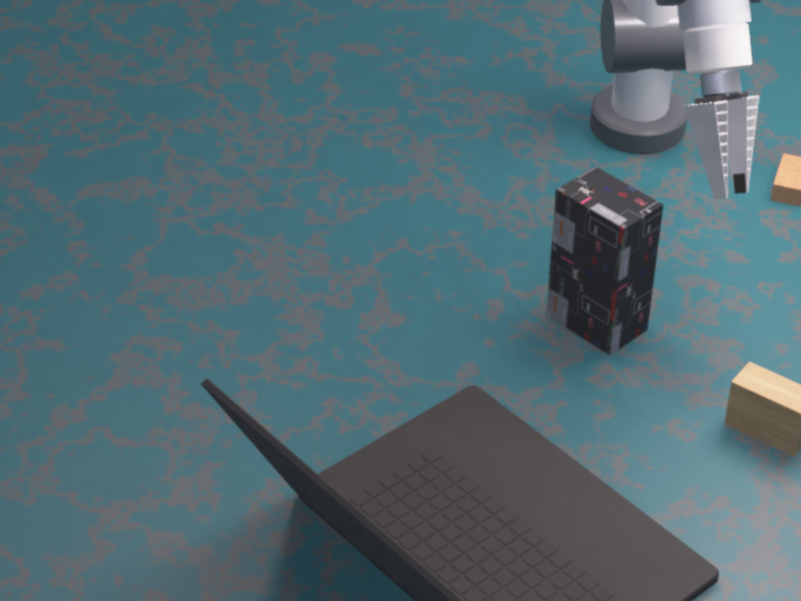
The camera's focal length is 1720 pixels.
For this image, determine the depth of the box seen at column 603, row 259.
6 ft

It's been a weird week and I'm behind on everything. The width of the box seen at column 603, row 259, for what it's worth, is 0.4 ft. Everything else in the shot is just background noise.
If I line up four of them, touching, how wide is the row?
1.6 ft

